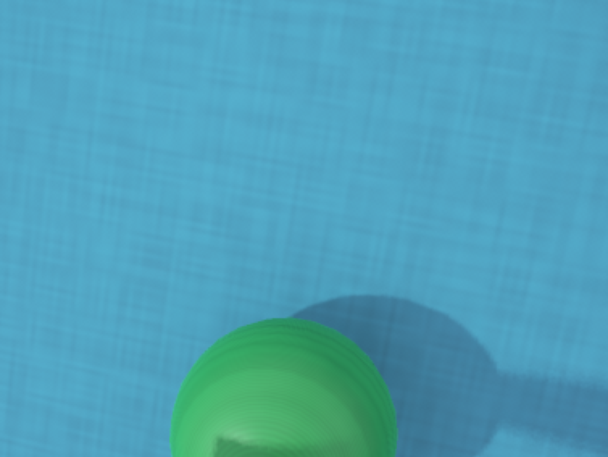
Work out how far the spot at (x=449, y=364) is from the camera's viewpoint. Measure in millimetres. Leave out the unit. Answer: 162
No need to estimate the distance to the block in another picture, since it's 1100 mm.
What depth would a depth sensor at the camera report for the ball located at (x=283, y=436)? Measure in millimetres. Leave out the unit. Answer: 127
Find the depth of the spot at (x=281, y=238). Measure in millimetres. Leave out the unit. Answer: 163
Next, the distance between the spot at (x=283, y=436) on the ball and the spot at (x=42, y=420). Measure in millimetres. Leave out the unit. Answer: 79
